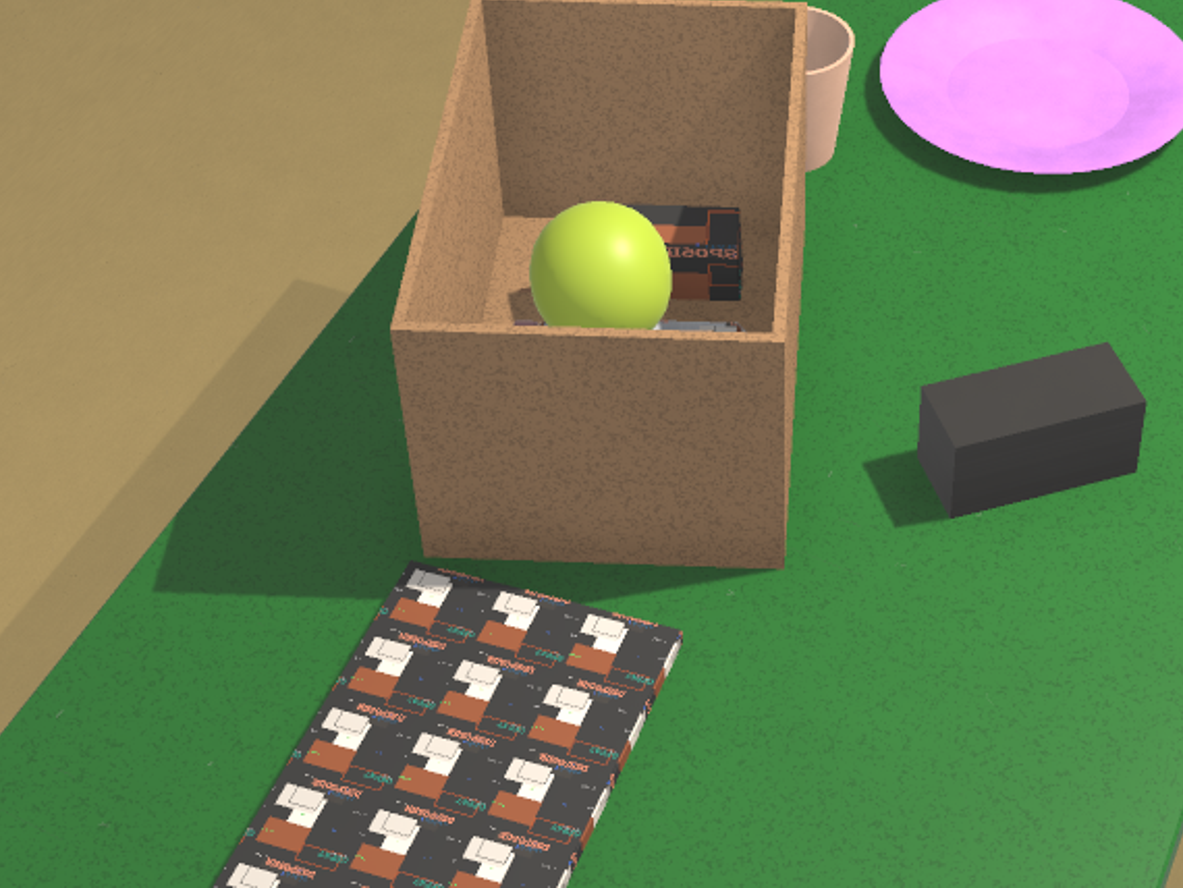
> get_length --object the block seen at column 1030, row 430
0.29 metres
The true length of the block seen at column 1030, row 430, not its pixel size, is 0.29 metres.
